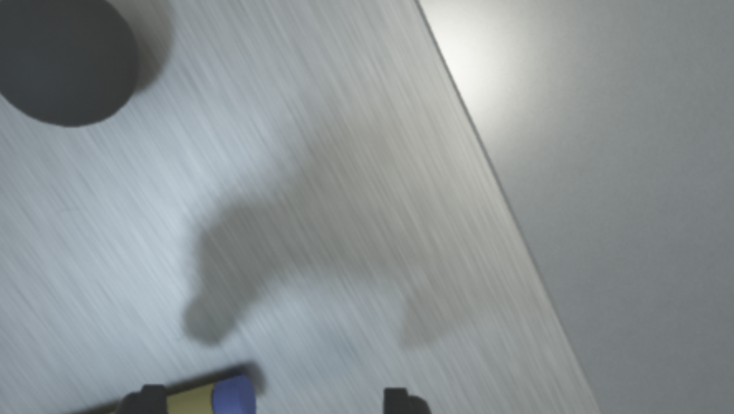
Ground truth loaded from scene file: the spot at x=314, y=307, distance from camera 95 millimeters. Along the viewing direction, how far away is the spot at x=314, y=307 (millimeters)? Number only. 95
